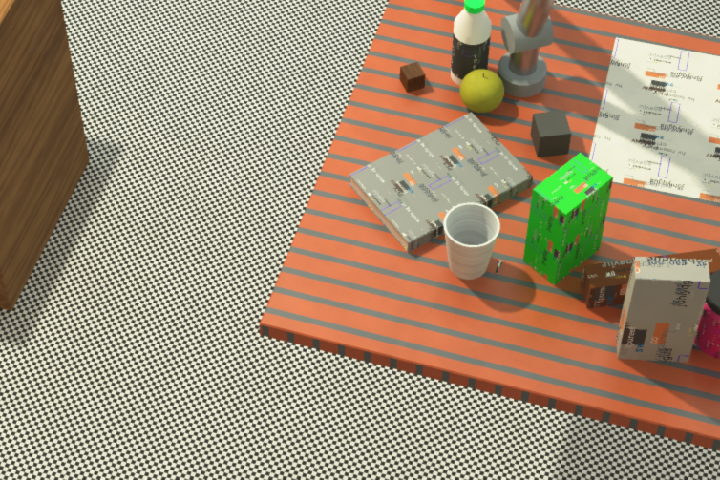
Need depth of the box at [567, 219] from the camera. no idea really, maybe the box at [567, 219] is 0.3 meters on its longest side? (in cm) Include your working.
Actual size ~ 19.4 cm
Endpoints: (553, 284), (579, 153)
Size in pixels = sqrt((579 - 553)**2 + (284 - 153)**2) = 134 px
Focal length ~ 1690 px
Distance = focal length * actual size / size in pixels = 1690 * 19.4 / 134 = 244.7 cm
